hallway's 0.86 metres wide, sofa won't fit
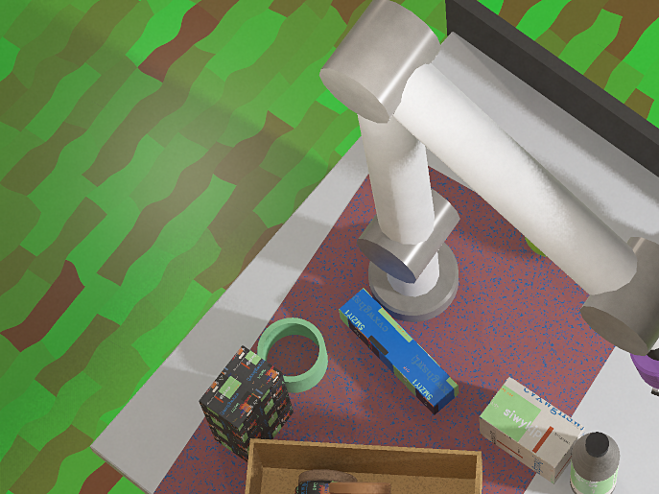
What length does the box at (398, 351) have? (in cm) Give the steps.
Depth ≈ 319.3 cm
Edges: (349, 300), (448, 402)
Apparent size = √((448 - 349)² + (402 - 300)²) = 142 px
Focal length ≈ 2370 px
Real size = depth × apparent size / focal length = 319.3 × 142 / 2370 = 19.1 cm
